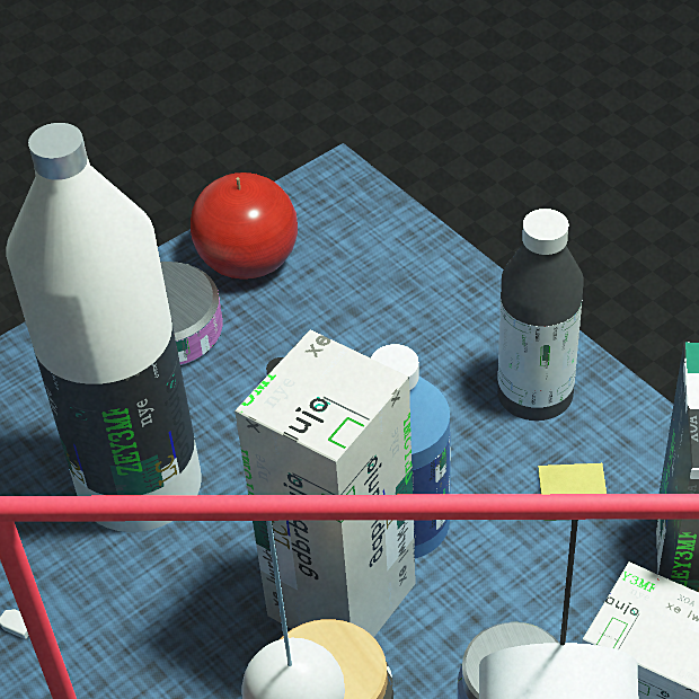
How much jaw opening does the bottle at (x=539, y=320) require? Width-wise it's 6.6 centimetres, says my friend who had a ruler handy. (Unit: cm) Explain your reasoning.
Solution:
Real size ~ 6.6 cm (from the question)
So the width is 6.6 cm.
